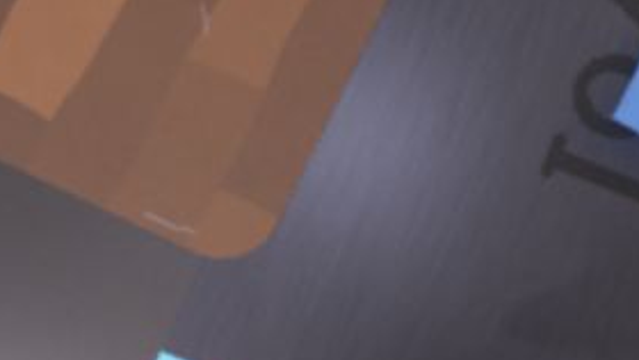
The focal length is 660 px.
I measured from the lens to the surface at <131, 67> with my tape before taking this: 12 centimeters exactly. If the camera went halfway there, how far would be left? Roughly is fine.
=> That would be 6 centimeters.
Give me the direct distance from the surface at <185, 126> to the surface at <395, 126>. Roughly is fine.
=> It comes to 3 centimeters.
